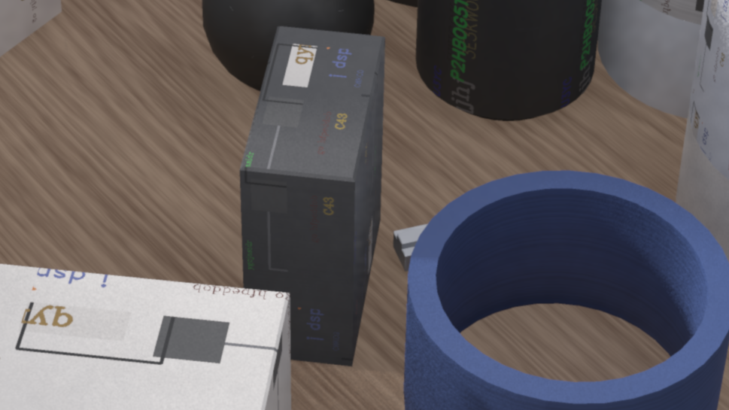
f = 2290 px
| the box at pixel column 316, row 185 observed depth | 25 inches |
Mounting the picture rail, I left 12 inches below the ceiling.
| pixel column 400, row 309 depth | 27 inches |
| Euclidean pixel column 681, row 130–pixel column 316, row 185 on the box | 7 inches |
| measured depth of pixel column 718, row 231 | 27 inches |
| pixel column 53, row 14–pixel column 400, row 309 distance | 7 inches |
